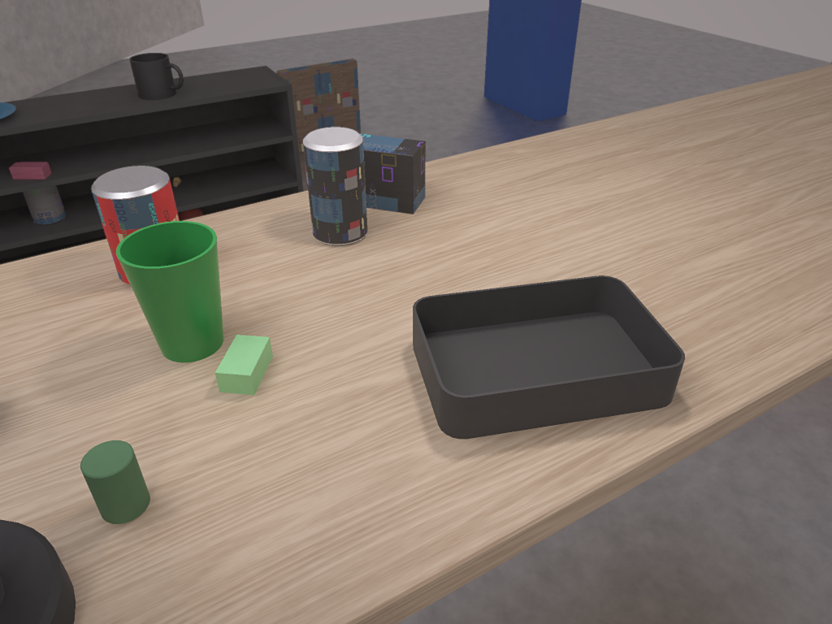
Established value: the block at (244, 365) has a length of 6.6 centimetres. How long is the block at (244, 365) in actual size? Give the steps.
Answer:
True size ≈ 6.6 cm (given)
So the length is 6.6 cm.
